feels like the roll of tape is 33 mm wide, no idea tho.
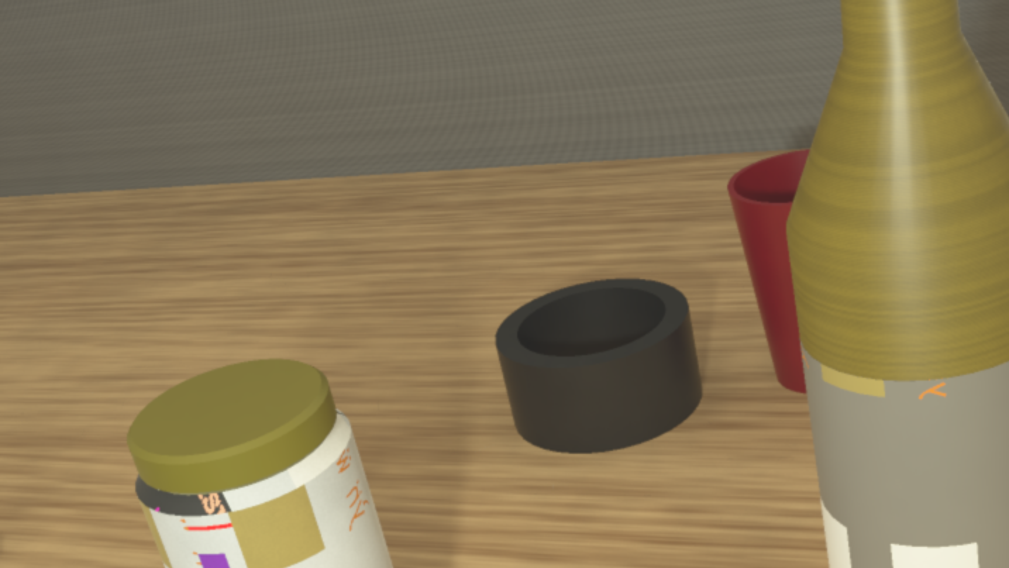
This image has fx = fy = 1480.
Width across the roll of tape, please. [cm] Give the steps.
Depth ~ 73.1 cm
Edges: (505, 385), (695, 347)
Size in pixels = sqrt((695 - 505)**2 + (385 - 347)**2) = 194 px
True size = depth * size in pixels / focal length = 73.1 * 194 / 1480 = 9.6 cm
